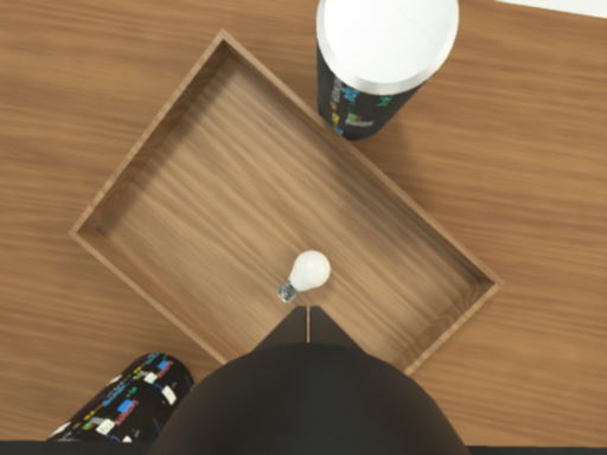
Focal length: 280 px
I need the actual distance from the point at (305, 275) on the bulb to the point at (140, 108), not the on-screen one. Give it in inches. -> 8.5 inches
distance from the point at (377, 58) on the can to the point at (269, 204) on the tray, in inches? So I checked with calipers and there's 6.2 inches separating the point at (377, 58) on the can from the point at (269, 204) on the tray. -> 6.2 inches
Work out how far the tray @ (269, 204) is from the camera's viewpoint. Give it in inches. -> 10.3 inches
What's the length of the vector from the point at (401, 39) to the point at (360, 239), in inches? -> 6.5 inches
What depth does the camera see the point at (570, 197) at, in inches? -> 9.8 inches
